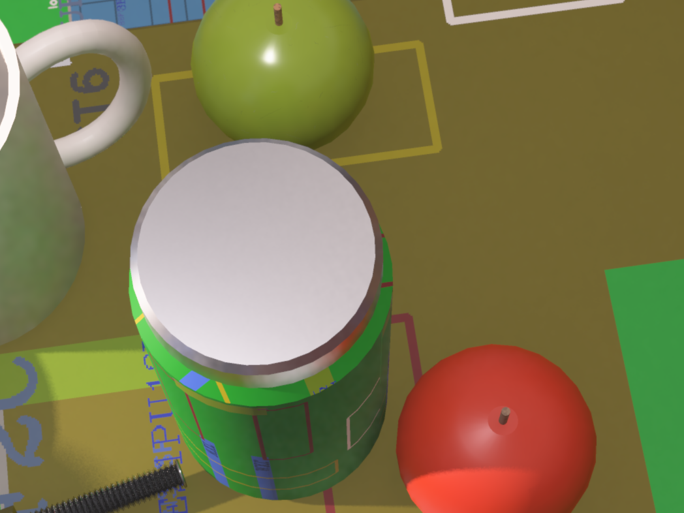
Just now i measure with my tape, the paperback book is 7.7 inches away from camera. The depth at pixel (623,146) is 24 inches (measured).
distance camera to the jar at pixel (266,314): 16.9 inches
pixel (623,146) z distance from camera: 24 inches
